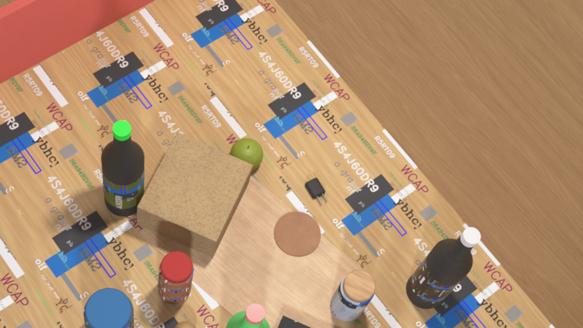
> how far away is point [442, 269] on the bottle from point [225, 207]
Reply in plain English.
Measured point to point, point [442, 269] on the bottle and point [225, 207] are 1.4 feet apart.
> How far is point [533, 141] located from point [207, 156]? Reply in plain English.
In the real scene, point [533, 141] and point [207, 156] are separated by 5.2 feet, point to point.
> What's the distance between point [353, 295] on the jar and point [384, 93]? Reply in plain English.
Taking depth into account, point [353, 295] on the jar and point [384, 93] are 4.8 feet apart.
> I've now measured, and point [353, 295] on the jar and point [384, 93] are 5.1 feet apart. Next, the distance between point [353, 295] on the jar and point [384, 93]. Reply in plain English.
The direct distance between point [353, 295] on the jar and point [384, 93] works out to 5.1 feet.
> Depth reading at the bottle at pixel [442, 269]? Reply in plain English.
The z-distance from the camera to the bottle at pixel [442, 269] is 5.9 feet.
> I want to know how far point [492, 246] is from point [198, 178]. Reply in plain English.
Between point [492, 246] and point [198, 178], the distance is 4.8 feet.
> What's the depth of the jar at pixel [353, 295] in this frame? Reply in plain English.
Seen from the camera, the jar at pixel [353, 295] lies at a depth of 6 feet.
